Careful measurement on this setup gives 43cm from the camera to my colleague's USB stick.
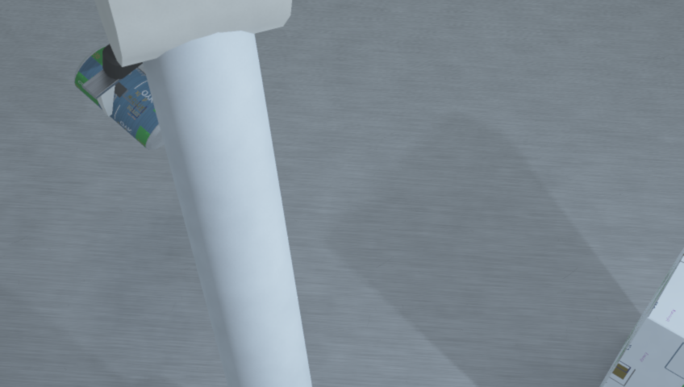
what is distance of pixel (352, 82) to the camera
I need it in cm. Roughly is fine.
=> 115
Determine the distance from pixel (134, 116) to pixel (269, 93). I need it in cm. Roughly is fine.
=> 33
